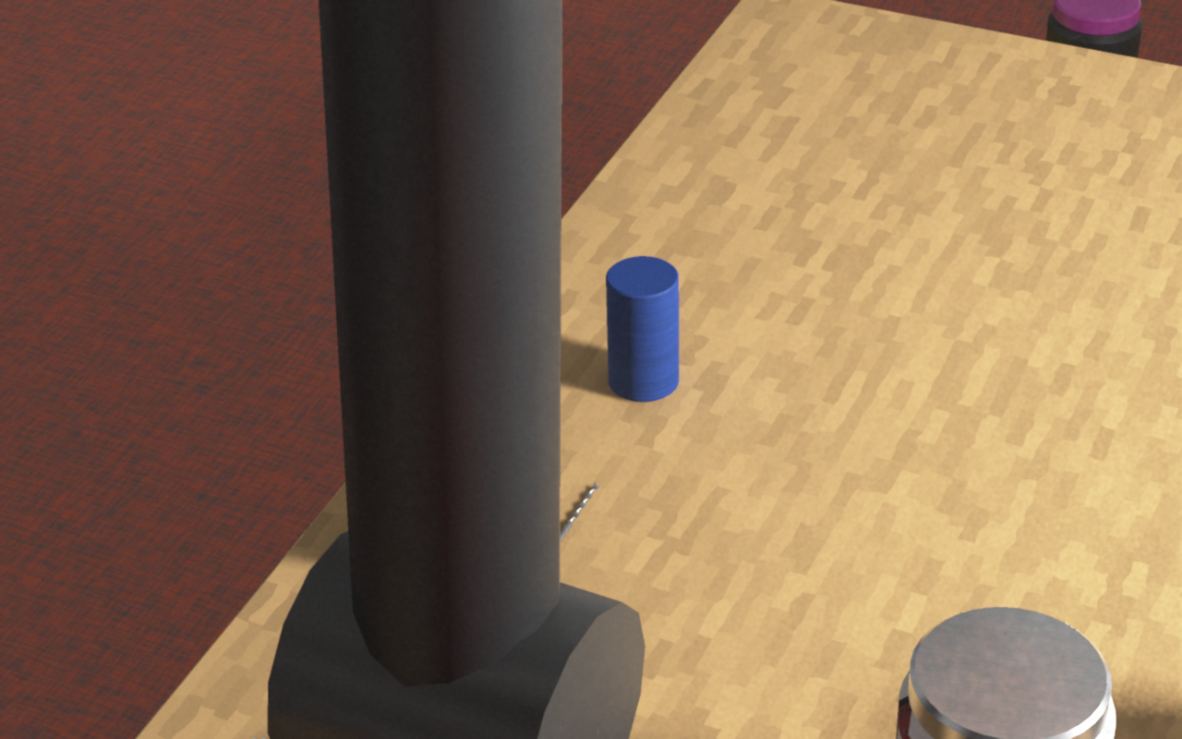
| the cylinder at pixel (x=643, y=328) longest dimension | 7.4 cm. |
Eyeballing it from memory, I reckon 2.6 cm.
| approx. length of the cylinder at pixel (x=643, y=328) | 7.4 cm. |
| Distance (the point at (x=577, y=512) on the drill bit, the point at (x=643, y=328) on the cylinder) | 10.4 cm. |
